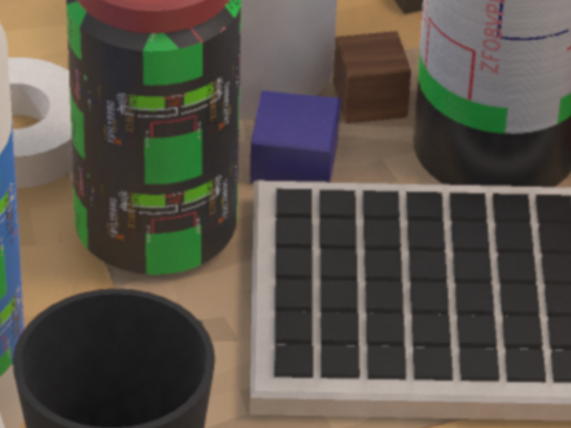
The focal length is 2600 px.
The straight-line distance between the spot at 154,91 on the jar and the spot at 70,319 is 11.8 cm.
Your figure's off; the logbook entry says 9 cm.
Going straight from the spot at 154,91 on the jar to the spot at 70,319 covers 9 cm.
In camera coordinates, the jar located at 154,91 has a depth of 79.4 cm.
